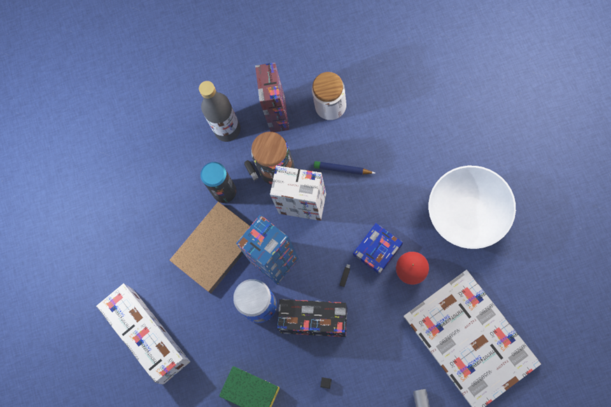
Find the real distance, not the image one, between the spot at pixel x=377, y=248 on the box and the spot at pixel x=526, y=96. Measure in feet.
1.5
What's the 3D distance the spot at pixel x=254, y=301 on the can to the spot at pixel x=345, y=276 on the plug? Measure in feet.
0.7
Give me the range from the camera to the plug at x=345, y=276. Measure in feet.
5.7
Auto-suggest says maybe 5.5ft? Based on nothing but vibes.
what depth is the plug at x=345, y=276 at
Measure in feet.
5.7
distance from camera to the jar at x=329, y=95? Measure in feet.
5.7
